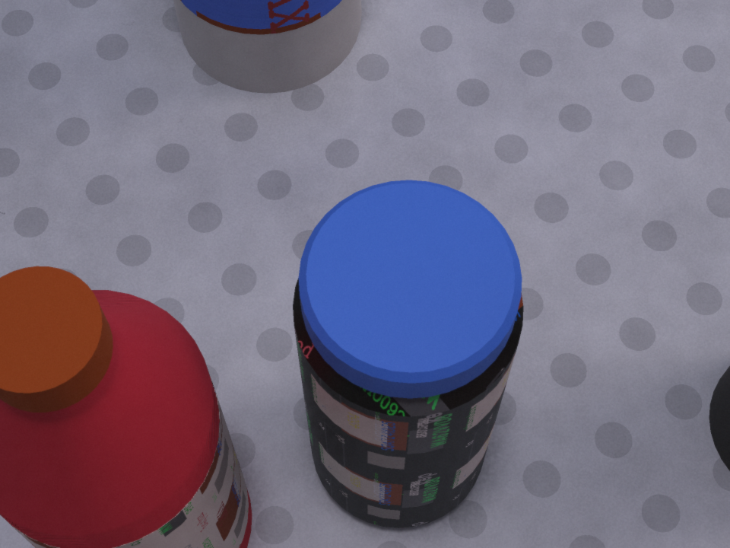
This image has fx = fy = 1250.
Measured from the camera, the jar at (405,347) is 11.9 inches away.
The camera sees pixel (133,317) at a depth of 12.3 inches.
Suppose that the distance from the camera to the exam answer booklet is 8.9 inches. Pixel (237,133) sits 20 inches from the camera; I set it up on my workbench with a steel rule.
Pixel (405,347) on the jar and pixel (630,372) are 7.1 inches apart.
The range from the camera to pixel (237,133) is 20 inches.
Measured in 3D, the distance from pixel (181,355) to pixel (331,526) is 5.5 inches.
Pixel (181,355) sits 12.8 inches from the camera.
